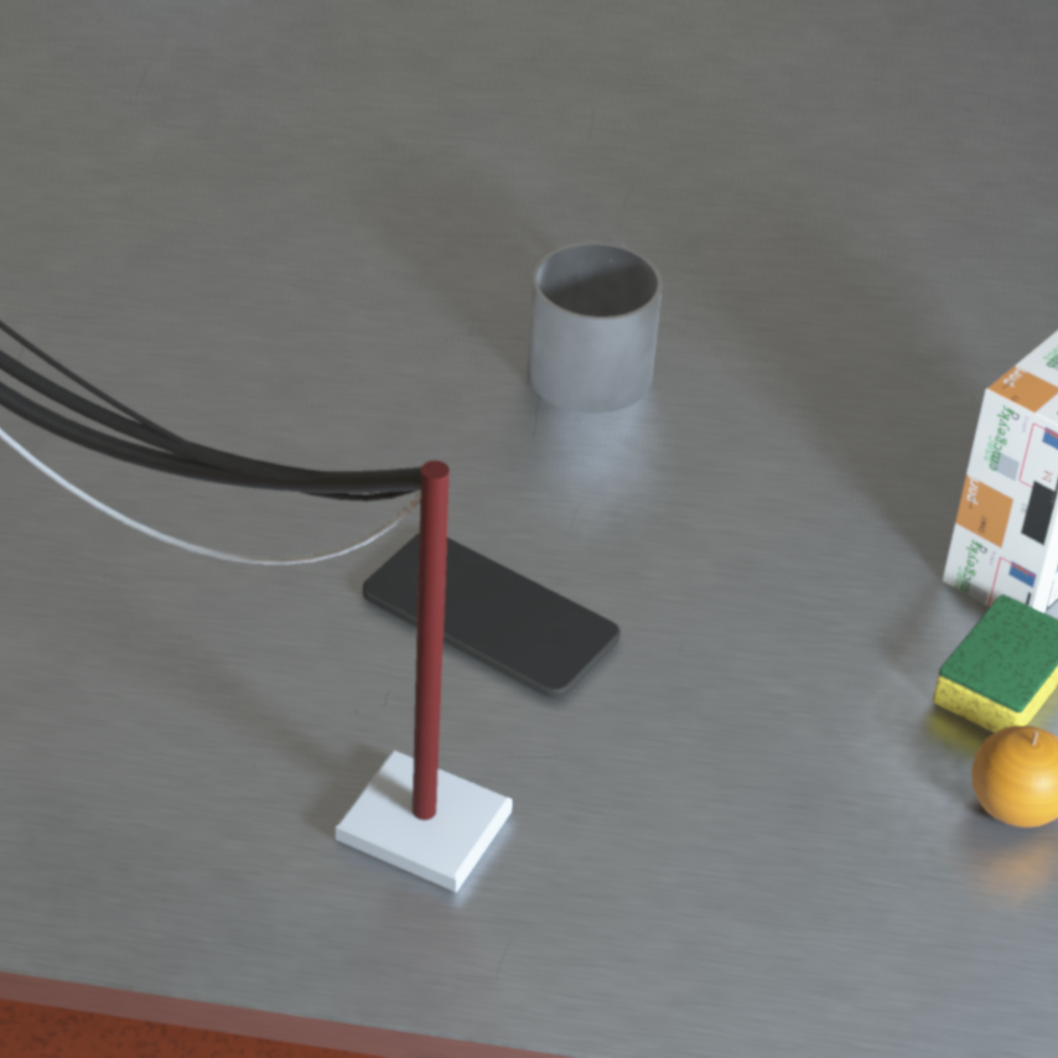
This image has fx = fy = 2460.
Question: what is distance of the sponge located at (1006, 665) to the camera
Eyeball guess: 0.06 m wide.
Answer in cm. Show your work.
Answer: Actual size ≈ 6.1 cm
Endpoints: (968, 635), (1047, 697)
Size in the image = sqrt((1047 - 968)^2 + (697 - 635)^2) = 100 px
Distance = focal length * actual size / size in the image = 2460 * 6.1 / 100 = 150.1 cm
